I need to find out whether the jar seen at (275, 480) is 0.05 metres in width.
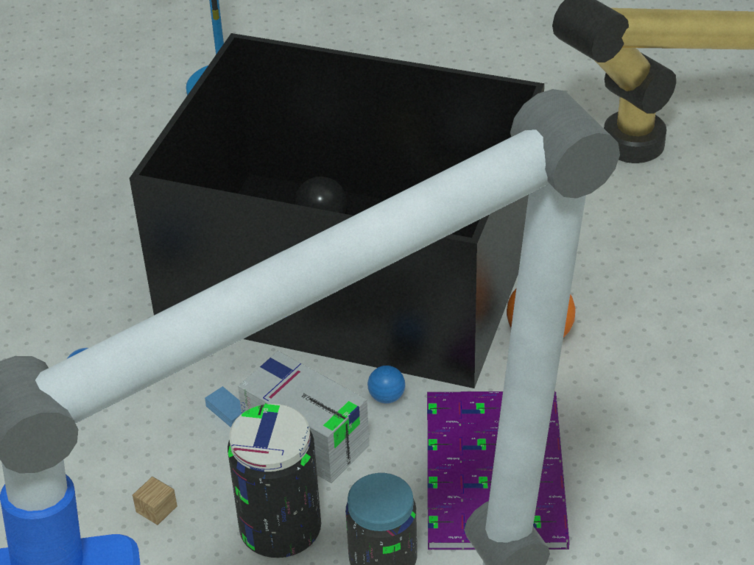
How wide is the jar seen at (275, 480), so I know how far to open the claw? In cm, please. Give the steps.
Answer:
Depth ≈ 152.2 cm
Edges: (232, 484), (317, 477)
Size in the image = √((317 − 232)² + (484 − 477)²) = 85 px
Focal length ≈ 1530 px
Physical size = depth × size in the image ÷ focal length = 152.2 × 85 ÷ 1530 = 8.5 cm
